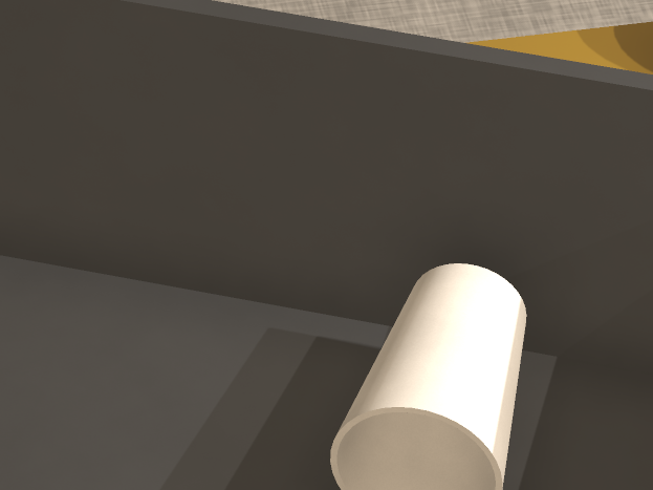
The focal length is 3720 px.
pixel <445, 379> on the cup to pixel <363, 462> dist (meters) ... 0.06
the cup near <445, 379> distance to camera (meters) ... 1.61
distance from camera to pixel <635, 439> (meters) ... 1.69
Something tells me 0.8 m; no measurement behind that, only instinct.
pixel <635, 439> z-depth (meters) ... 1.69
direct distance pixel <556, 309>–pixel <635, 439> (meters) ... 0.07
